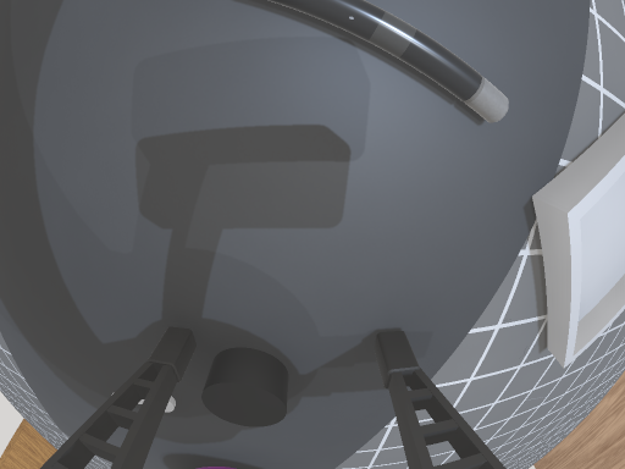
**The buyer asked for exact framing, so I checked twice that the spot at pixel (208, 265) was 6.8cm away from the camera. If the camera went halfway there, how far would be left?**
3.4cm

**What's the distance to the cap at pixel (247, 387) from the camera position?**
6.7cm

